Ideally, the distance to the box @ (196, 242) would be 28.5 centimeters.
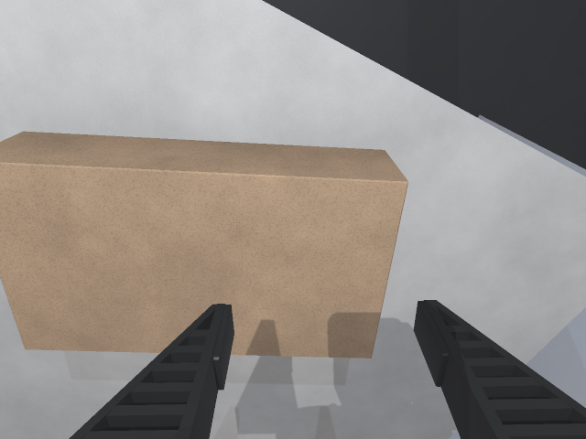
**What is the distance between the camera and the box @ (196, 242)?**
~23.5 centimeters

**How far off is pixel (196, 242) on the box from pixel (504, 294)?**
~26.1 centimeters

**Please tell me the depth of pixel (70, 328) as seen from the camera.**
~26.4 centimeters

